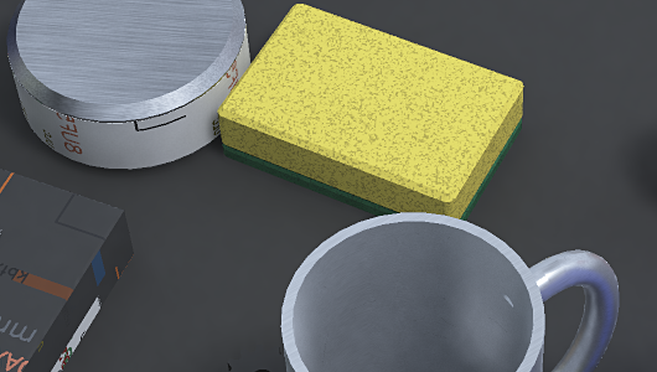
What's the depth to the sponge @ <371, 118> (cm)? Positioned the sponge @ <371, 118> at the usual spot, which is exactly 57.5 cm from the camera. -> 57.5
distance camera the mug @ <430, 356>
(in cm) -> 50.3
